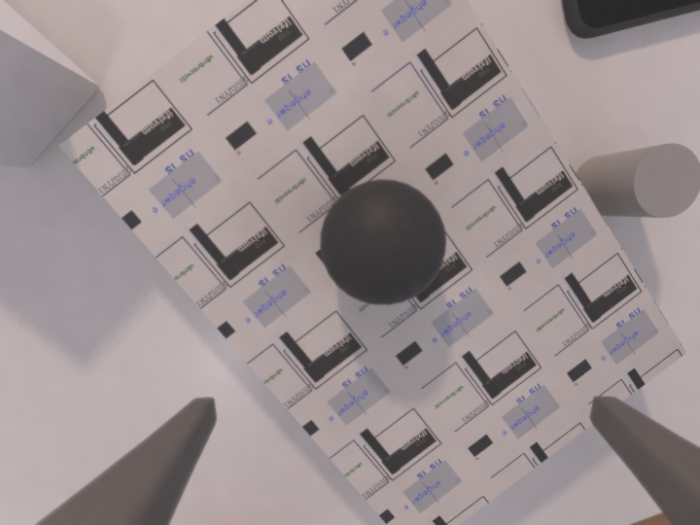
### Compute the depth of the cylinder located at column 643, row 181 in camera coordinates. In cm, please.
I'd say 15.5cm.

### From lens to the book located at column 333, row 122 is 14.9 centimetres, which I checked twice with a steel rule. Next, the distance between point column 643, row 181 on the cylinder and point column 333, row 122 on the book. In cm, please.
I get 12.5cm.

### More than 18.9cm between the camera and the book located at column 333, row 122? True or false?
False

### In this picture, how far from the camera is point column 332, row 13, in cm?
14.4cm.

